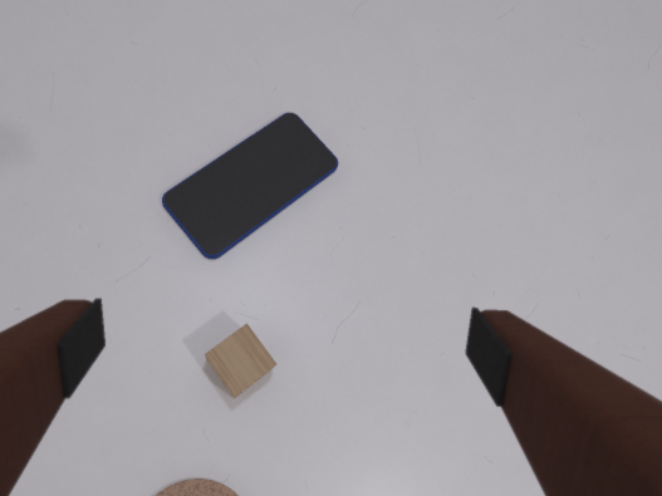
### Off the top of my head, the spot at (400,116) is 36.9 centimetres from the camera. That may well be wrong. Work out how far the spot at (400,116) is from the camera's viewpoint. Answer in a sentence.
The camera sees the spot at (400,116) at a depth of 53.4 centimetres.

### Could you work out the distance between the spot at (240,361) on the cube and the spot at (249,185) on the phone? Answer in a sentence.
The Euclidean distance from the spot at (240,361) on the cube to the spot at (249,185) on the phone measures 16.3 centimetres.

